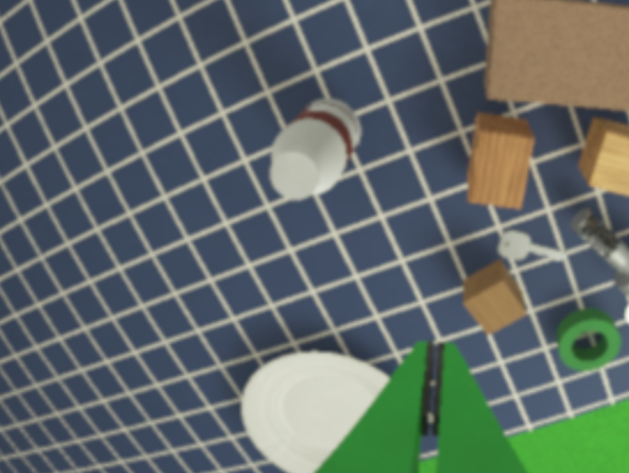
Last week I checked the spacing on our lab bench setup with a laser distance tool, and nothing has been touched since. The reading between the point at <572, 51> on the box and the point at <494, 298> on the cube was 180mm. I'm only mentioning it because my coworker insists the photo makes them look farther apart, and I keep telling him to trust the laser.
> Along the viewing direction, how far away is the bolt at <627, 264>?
389mm.
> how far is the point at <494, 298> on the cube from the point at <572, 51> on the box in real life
180mm.
